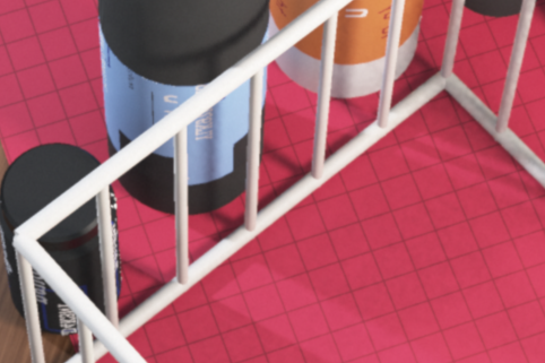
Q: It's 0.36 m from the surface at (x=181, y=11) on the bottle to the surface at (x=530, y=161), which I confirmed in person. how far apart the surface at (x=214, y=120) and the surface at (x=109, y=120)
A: 0.1 m.
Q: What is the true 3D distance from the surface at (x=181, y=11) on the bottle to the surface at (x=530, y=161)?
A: 0.36 m.
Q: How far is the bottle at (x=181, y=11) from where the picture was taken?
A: 1.57 m.
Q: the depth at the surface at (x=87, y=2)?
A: 1.9 m.
